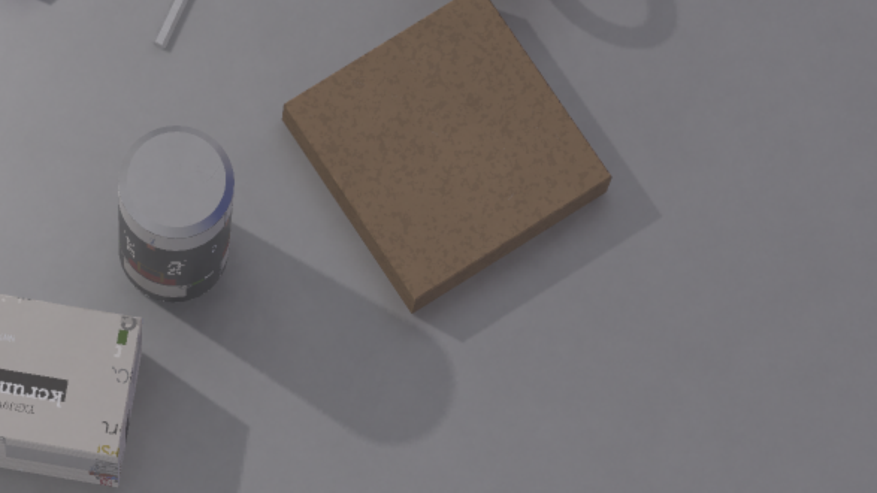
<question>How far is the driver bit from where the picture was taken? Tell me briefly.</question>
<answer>That's 7.3 feet.</answer>
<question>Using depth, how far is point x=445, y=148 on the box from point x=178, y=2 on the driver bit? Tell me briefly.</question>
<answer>Estimated: 0.5 feet.</answer>
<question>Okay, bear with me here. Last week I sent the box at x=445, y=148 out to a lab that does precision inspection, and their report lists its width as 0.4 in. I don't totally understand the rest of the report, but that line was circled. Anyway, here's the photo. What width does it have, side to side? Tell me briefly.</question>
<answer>That 0.4 in doesn't fit this picture. I'd estimate 0.4 feet.</answer>
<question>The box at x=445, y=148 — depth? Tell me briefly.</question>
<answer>The camera is 7.1 feet from the box at x=445, y=148.</answer>
